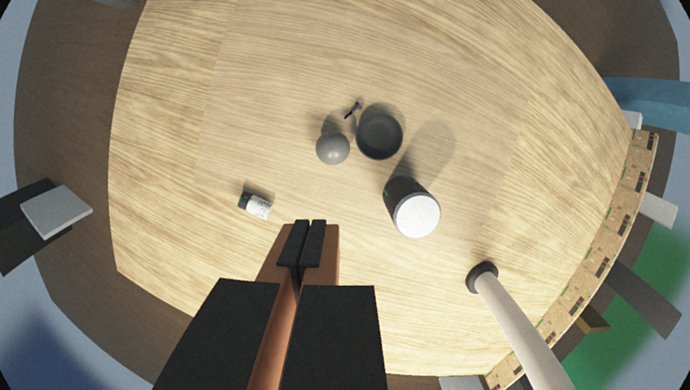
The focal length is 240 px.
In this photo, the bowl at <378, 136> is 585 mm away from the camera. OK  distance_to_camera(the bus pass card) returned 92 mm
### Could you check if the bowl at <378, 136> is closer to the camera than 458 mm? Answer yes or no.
no

